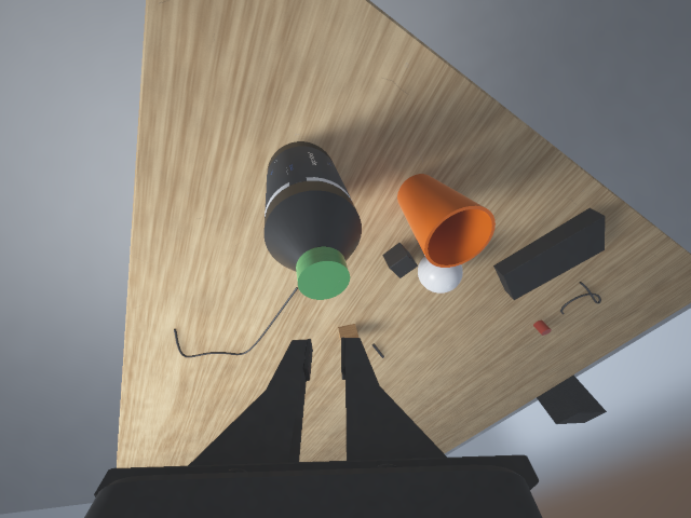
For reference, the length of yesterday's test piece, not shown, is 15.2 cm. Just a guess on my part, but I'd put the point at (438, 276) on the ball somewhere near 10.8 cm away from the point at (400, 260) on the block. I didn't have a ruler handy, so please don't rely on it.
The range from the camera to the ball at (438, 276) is 32.9 cm.
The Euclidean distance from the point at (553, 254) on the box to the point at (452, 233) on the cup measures 22.5 cm.
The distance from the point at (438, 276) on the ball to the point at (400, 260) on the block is 5.2 cm.
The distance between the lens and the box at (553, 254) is 38.8 cm.
